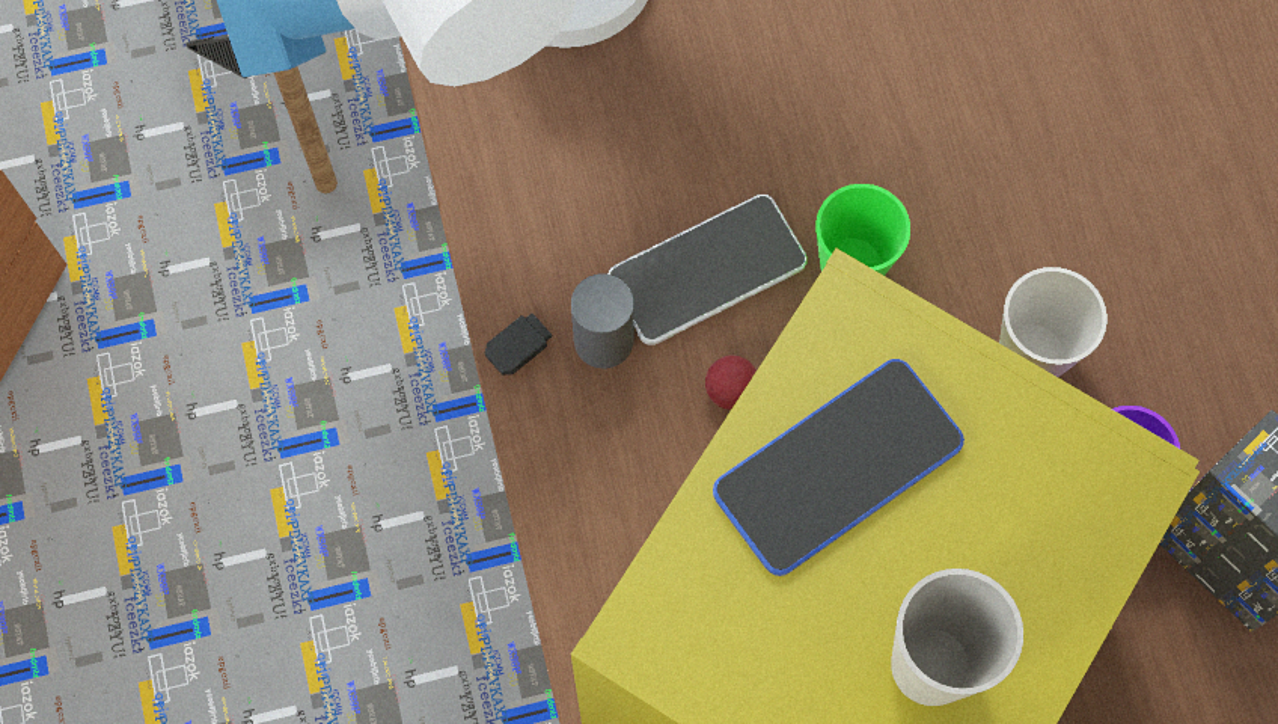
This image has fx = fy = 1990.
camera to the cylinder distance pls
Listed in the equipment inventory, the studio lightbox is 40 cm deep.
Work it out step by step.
Actual size ≈ 4.3 cm
Opposite edges: (573, 321), (633, 321)
Size in pixels = 633 - 573 = 60 px
Depth = focal length · actual size / size in pixels = 1990 · 4.3 / 60 = 142.6 cm
